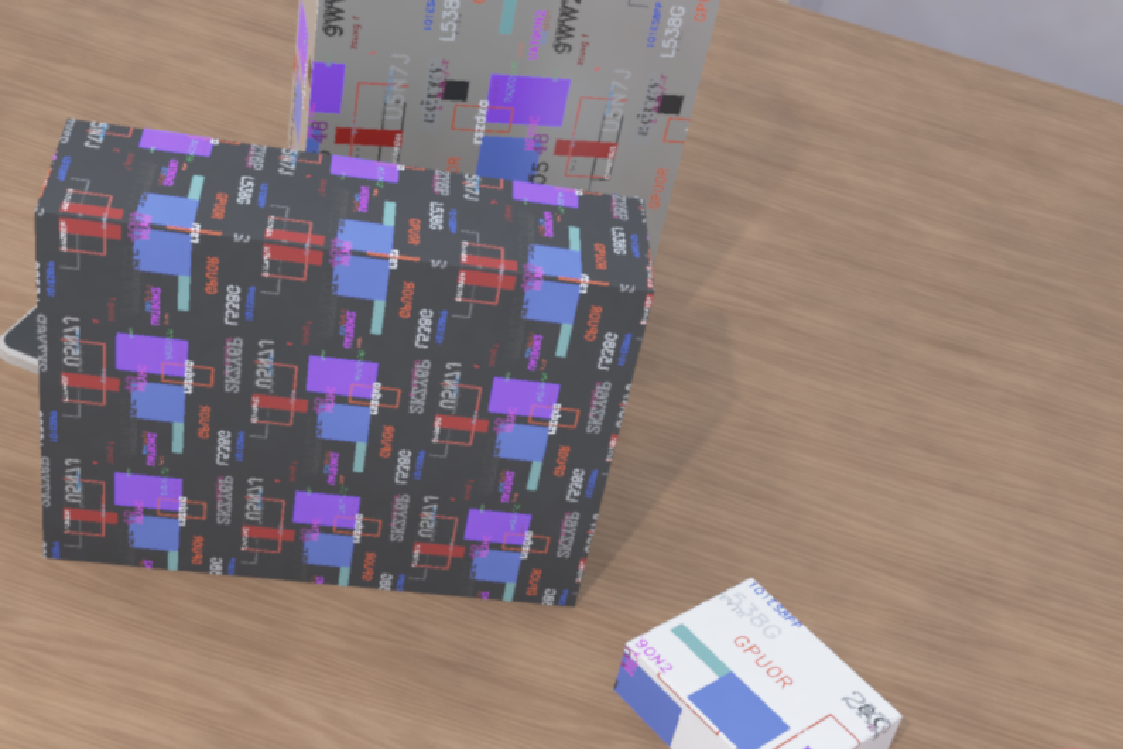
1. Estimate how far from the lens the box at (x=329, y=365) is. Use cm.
roughly 61.7 centimeters
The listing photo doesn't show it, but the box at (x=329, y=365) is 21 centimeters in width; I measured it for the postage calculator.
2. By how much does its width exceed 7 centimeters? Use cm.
14 centimeters
